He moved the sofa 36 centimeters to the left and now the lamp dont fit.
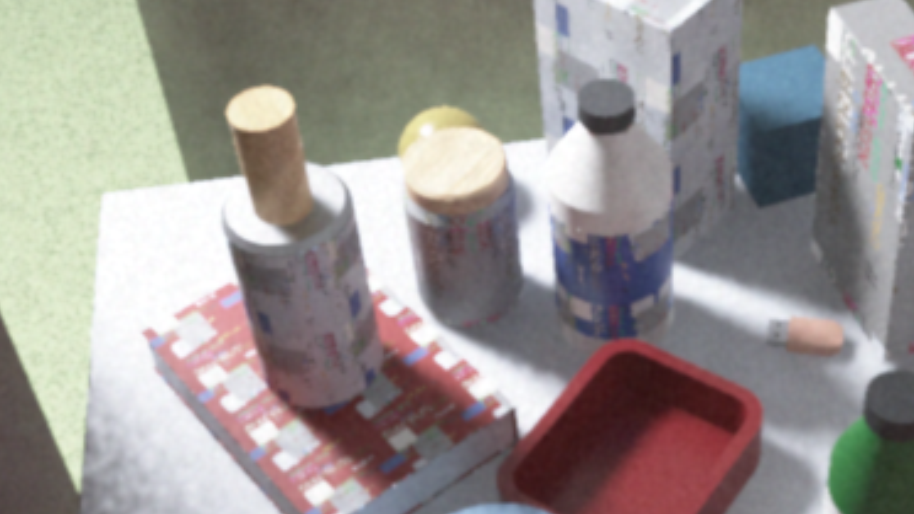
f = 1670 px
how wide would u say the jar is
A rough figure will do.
6 centimeters
